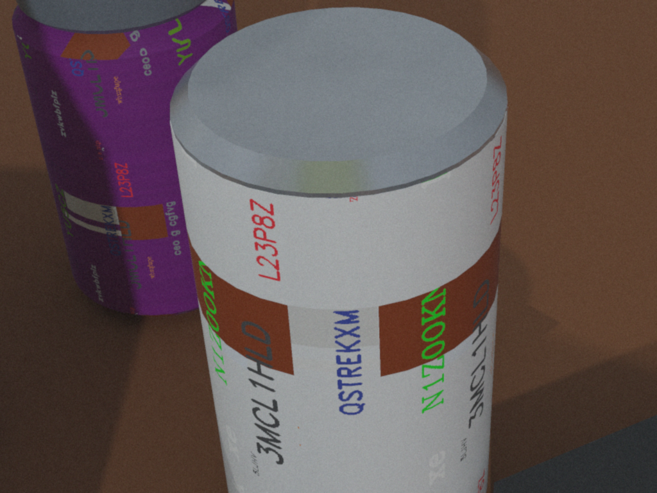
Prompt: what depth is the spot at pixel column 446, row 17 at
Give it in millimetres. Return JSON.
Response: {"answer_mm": 501}

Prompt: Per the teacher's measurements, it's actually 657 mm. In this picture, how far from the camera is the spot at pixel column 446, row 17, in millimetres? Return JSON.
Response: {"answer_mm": 657}

